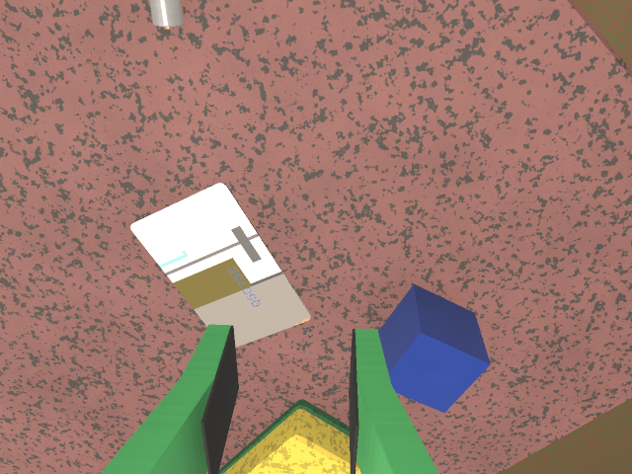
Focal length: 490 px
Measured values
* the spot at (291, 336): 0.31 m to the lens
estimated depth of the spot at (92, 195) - 0.272 m.
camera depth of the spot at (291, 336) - 0.31 m.
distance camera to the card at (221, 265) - 0.286 m.
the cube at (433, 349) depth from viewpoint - 0.25 m.
